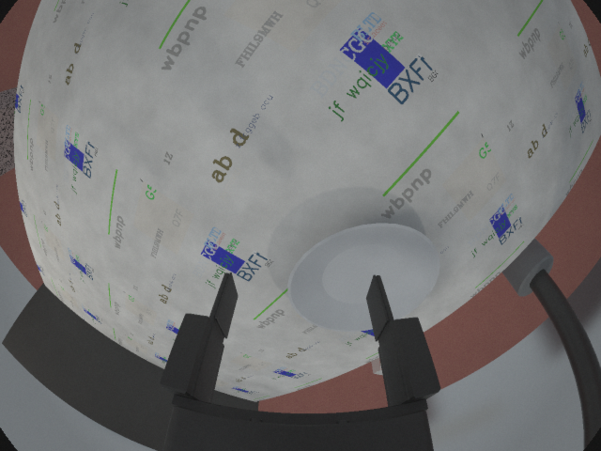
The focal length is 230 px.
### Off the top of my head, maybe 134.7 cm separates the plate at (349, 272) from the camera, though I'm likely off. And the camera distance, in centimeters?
21.7 cm

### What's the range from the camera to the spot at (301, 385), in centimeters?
42.6 cm

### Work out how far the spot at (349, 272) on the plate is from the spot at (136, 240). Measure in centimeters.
24 cm

